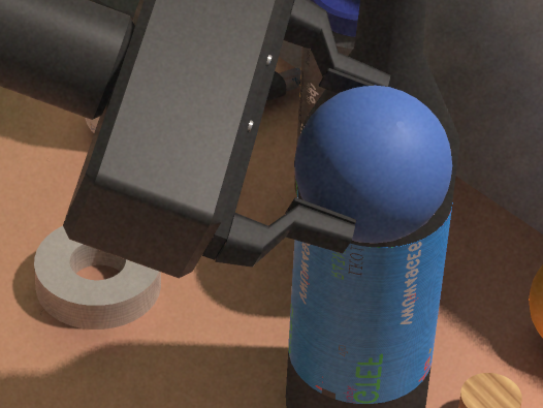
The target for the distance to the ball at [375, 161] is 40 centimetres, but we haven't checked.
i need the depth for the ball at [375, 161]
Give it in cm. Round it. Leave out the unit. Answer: 76
